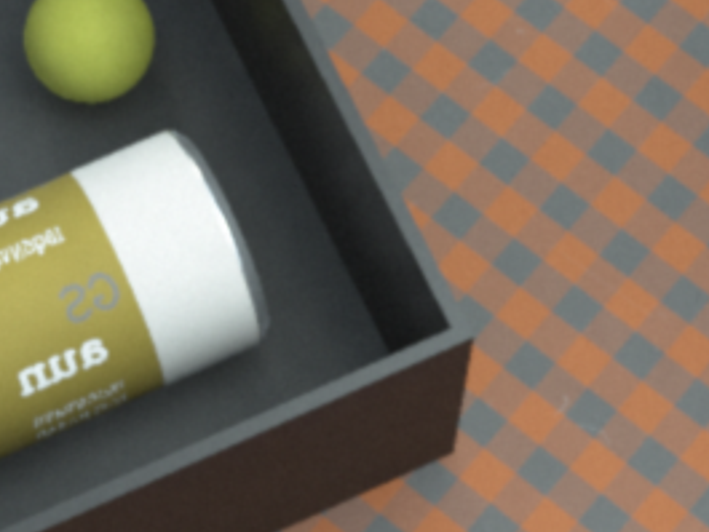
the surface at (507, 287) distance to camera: 111.1 centimetres
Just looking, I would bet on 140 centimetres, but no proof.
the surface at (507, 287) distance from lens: 111.1 centimetres
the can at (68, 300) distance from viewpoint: 102.7 centimetres
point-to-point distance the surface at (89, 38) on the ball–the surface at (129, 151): 5.2 centimetres
